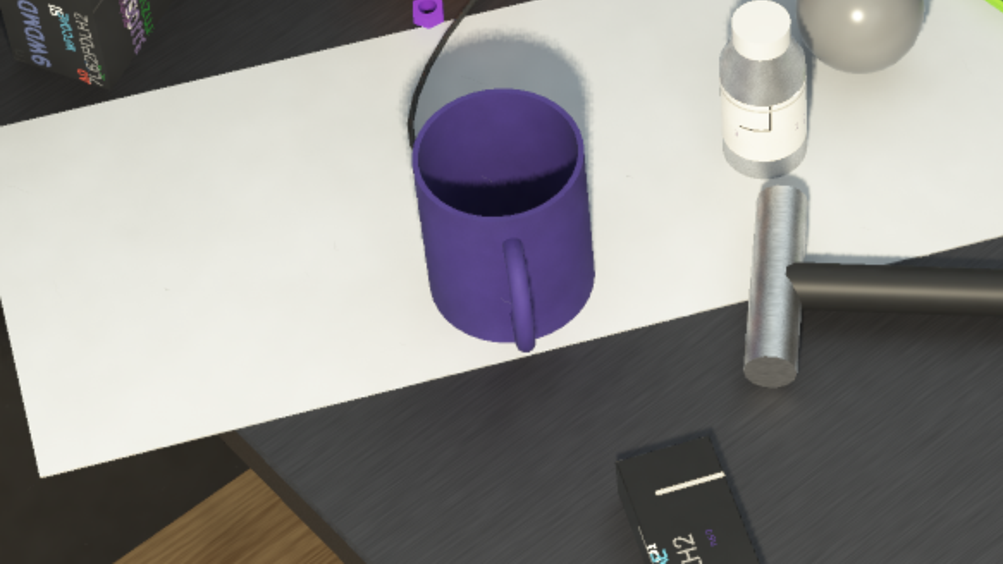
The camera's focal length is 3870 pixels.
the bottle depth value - 6.5 feet
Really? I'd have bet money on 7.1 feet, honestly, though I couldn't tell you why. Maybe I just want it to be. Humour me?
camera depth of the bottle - 6.5 feet
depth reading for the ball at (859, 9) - 6.7 feet
